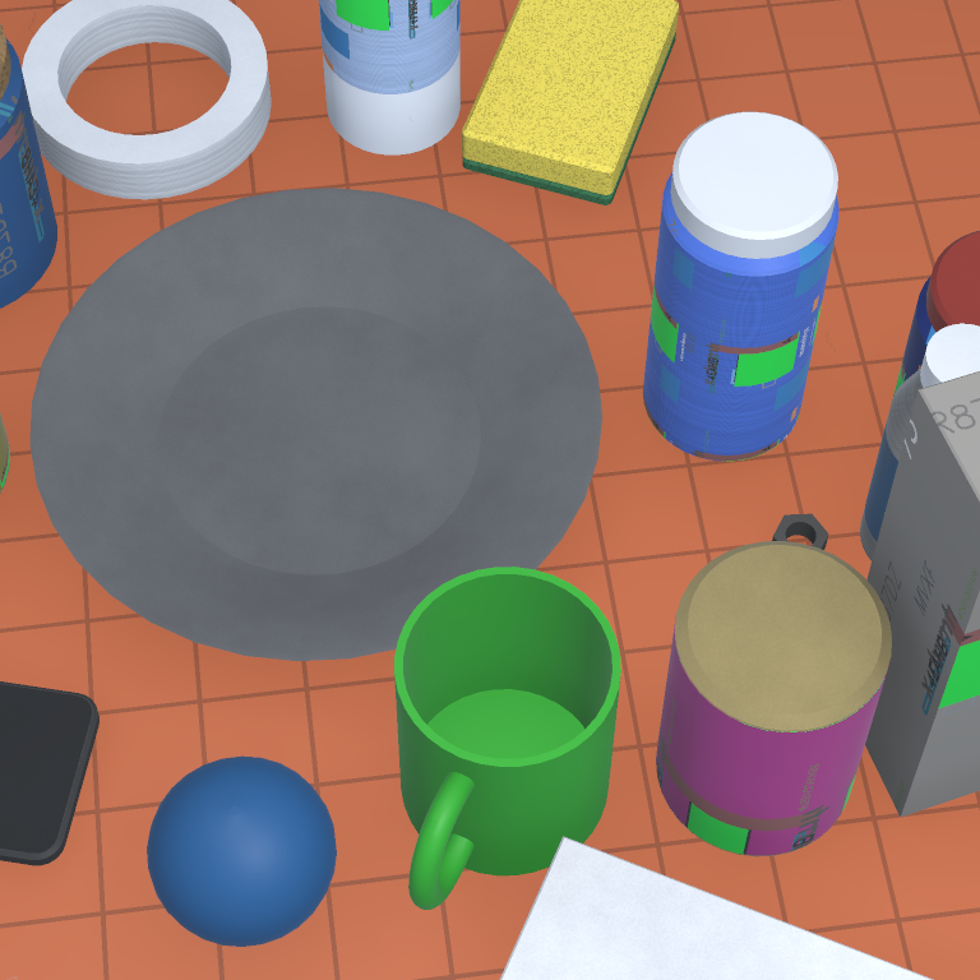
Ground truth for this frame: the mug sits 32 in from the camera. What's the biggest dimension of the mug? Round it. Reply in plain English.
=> It's 4 in long.
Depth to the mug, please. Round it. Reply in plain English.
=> I'll go with the given 32 in.
